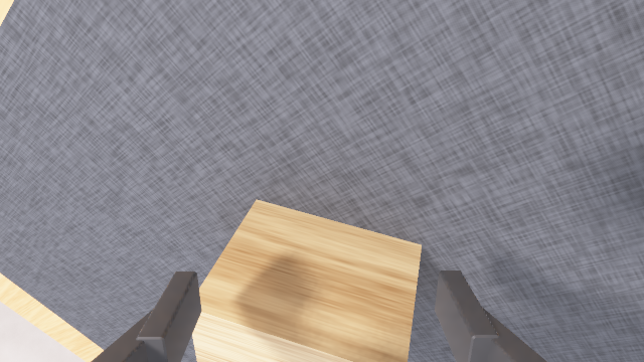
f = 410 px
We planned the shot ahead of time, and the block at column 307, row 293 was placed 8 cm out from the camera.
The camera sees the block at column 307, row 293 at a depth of 8 cm.
